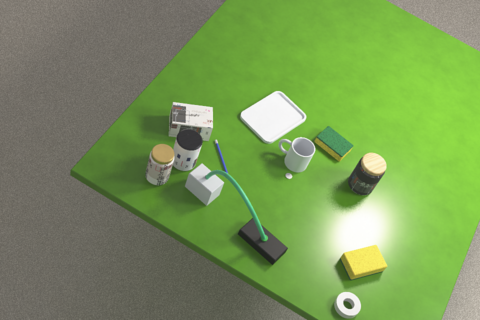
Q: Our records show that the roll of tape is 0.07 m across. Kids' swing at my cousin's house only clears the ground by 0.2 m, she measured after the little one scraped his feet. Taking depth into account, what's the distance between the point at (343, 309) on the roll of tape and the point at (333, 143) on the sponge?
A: 0.57 m.
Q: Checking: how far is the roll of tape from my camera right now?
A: 2.06 m.
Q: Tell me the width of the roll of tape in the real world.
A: 0.07 m.
